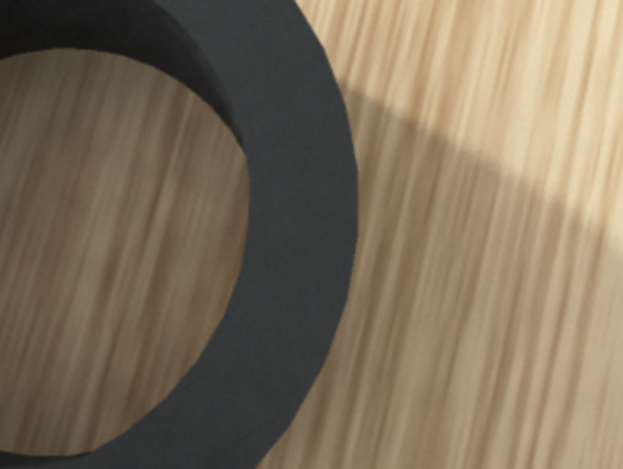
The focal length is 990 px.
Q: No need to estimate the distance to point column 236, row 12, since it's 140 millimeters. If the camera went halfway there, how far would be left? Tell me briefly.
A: It works out to 70 millimeters.
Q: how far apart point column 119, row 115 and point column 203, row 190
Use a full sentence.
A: In the real scene, point column 119, row 115 and point column 203, row 190 are separated by 21 millimeters, point to point.
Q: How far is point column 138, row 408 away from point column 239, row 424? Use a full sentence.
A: Going straight from point column 138, row 408 to point column 239, row 424 covers 51 millimeters.
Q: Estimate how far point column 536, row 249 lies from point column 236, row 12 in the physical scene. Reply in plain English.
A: Straight-line distance, point column 236, row 12 to point column 536, row 249: 76 millimeters.
